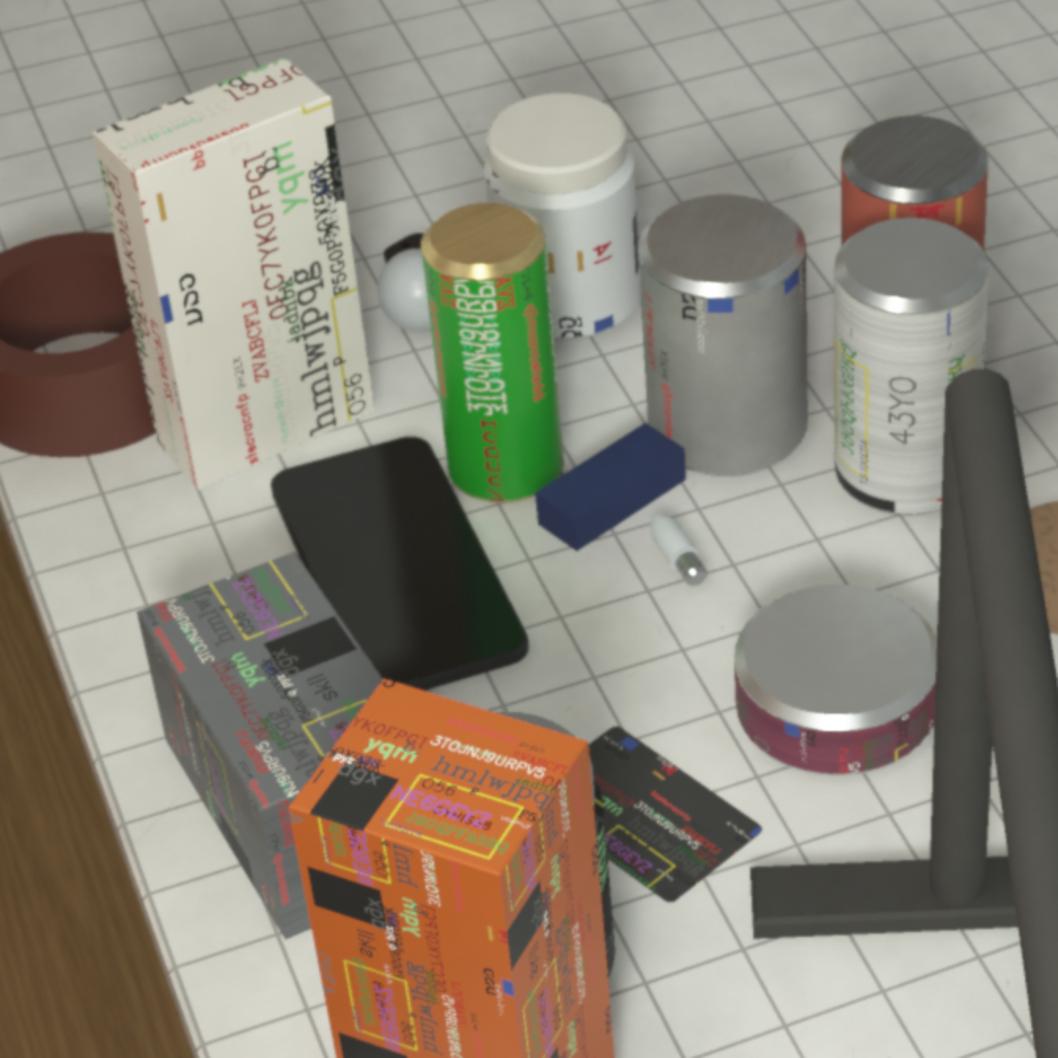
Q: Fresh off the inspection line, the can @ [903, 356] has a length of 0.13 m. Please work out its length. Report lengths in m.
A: 0.13 m
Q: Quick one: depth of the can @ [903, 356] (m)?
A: 1.21 m
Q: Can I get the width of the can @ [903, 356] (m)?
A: 0.06 m
